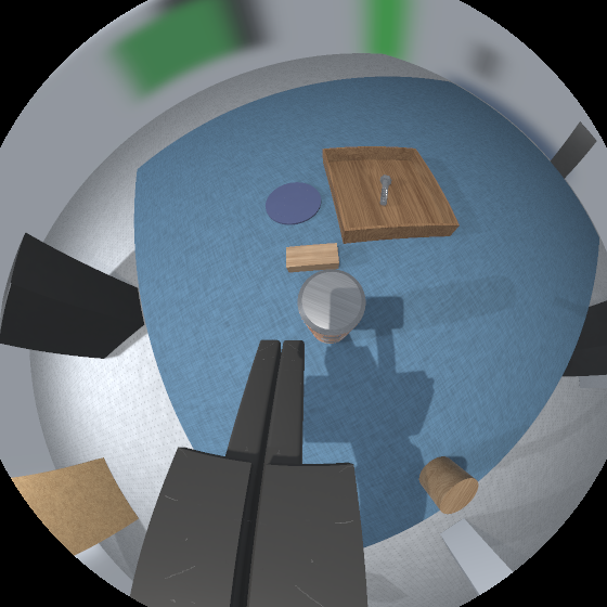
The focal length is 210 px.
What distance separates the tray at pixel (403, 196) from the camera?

approx. 0.322 m

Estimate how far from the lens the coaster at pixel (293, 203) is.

approx. 0.338 m

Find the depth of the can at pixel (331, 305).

approx. 0.157 m

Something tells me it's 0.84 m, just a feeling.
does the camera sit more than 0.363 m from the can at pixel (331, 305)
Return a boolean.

false

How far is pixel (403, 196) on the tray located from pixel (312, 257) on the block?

approx. 0.215 m

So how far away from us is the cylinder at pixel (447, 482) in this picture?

approx. 0.154 m

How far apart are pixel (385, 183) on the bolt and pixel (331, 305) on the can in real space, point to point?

approx. 0.292 m

